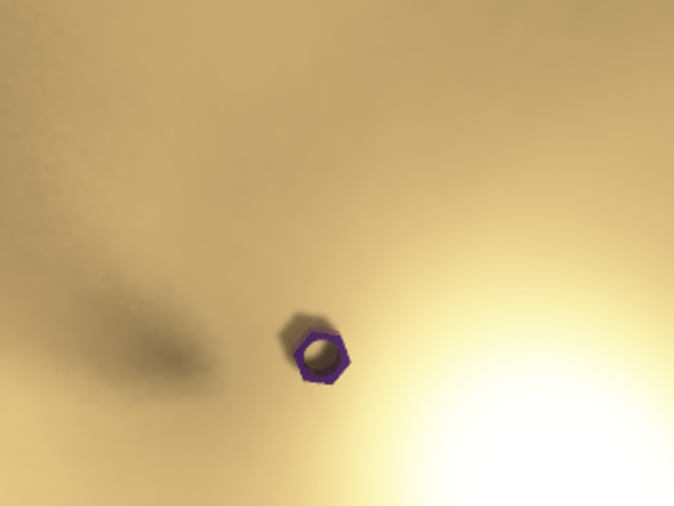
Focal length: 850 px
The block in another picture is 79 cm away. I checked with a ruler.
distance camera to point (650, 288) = 17 cm.
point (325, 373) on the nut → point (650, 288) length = 7 cm.
